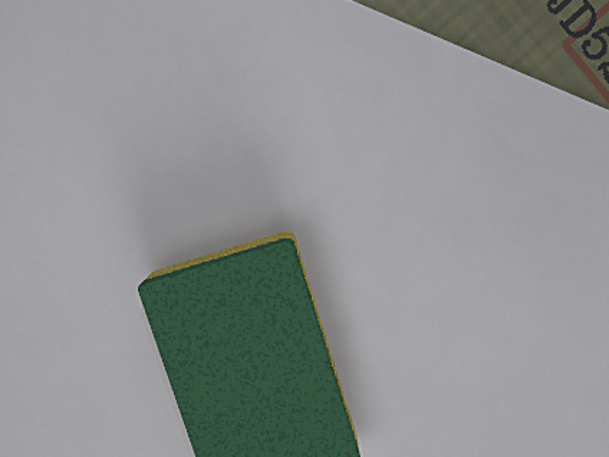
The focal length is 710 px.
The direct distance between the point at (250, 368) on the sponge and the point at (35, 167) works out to 130 millimeters.
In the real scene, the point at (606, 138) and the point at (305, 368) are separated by 167 millimeters, point to point.
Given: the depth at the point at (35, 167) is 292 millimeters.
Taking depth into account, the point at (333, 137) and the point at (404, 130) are 29 millimeters apart.
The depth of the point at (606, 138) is 291 millimeters.
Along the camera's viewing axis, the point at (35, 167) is 292 millimeters out.
